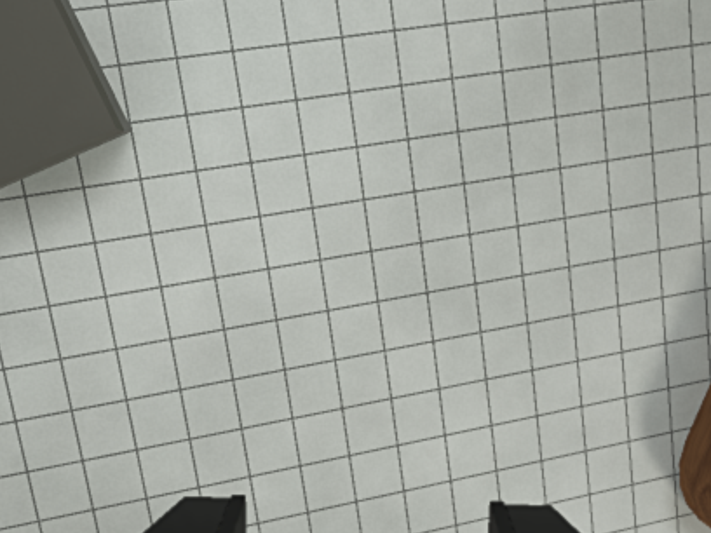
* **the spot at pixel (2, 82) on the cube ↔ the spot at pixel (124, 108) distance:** 1.7 in
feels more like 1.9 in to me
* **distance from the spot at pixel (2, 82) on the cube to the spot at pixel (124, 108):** 1.7 in
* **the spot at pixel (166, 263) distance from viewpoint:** 9.1 in
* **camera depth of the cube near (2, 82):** 7.1 in
